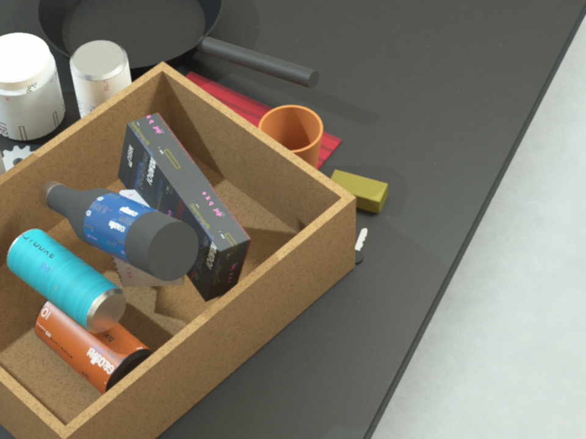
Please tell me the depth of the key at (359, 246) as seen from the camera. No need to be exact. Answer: 158 cm.
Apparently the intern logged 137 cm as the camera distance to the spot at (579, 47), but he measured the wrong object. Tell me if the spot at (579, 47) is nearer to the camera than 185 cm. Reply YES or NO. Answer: NO.
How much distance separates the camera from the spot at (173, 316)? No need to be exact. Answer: 153 cm.
